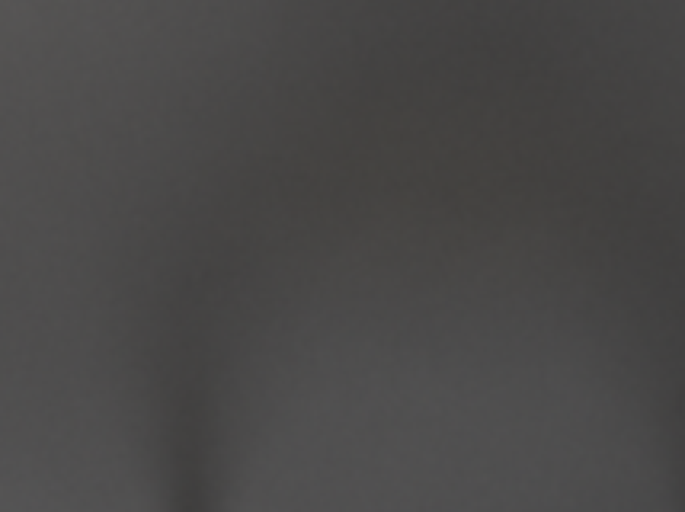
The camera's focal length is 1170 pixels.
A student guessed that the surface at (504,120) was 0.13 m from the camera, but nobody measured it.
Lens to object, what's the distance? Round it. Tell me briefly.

The surface at (504,120) sits about 0.12 m away.

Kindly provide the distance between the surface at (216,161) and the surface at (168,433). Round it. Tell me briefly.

About 0.04 m.

